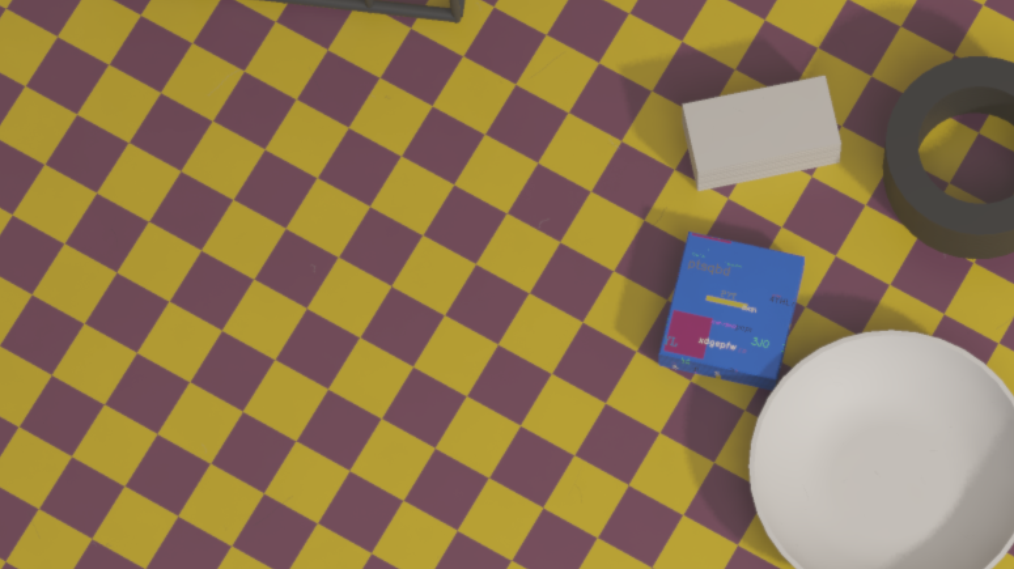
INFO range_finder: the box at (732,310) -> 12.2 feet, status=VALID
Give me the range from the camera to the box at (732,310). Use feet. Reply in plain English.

The depth is 12.2 feet.

